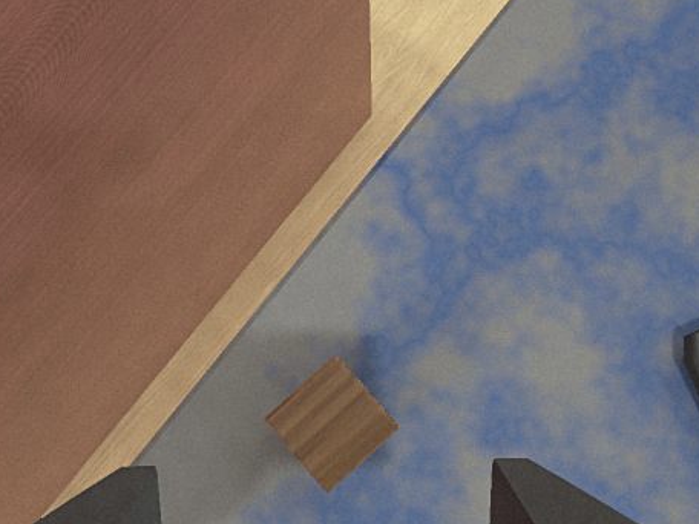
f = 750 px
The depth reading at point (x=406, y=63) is 1.04 meters.
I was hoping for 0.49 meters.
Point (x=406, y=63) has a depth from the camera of 1.04 meters.
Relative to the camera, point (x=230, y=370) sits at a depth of 0.2 meters.
